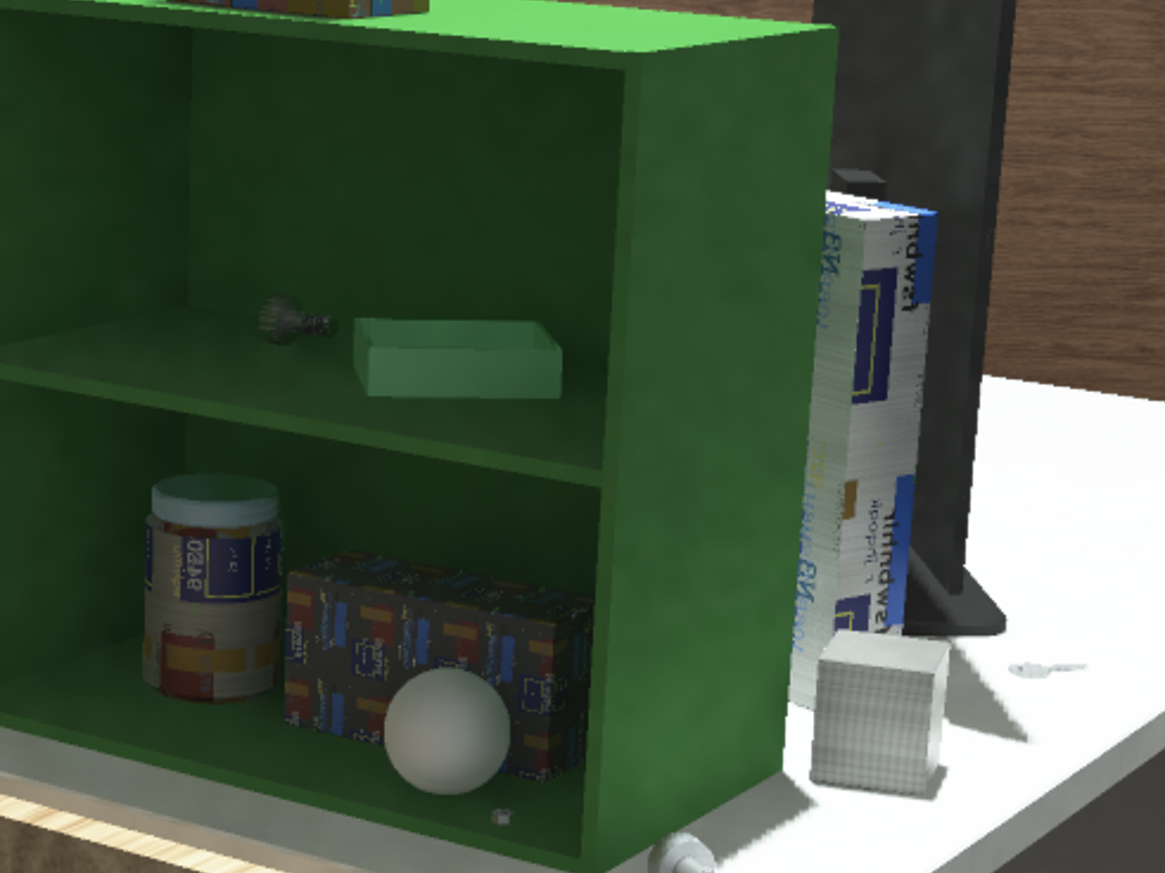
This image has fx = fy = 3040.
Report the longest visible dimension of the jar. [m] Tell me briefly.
Around 0.13 m long.
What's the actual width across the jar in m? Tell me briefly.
0.08 m, roughly.
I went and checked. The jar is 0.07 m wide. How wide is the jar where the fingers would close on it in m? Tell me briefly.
0.07 m wide.
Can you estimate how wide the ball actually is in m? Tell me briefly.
0.06 m
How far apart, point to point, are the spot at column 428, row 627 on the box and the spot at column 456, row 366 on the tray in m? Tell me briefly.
0.13 m
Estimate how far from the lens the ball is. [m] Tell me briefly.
Depth: 1.43 m.
